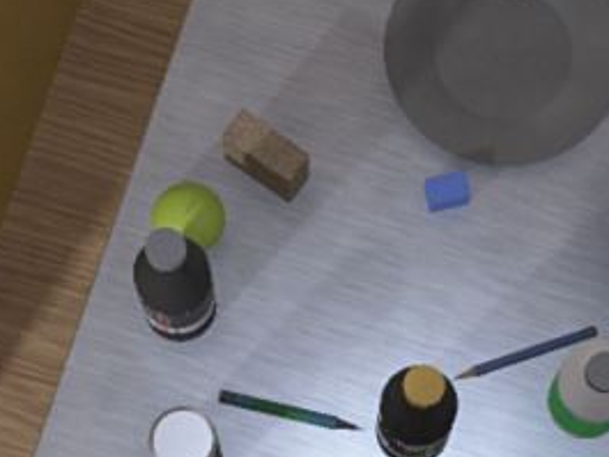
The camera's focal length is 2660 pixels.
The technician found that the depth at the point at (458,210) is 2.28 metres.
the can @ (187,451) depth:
2.1 metres
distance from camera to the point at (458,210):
2.28 metres
